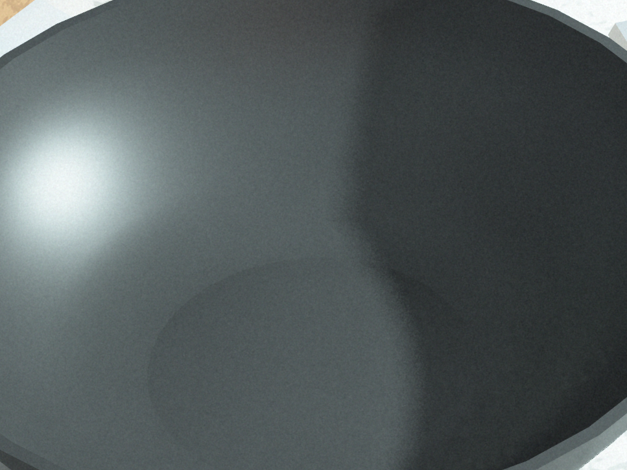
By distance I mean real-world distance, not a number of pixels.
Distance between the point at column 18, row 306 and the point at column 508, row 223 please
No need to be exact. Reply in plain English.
I get 5 in.

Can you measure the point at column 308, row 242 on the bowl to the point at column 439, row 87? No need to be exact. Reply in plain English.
Approximately 2 in.

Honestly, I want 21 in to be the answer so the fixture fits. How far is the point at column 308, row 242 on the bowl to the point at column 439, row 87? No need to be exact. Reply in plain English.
approx 2 in

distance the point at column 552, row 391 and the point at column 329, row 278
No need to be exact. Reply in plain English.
It comes to 3 in.

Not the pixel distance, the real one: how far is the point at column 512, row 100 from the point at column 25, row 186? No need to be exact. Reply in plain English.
~5 in

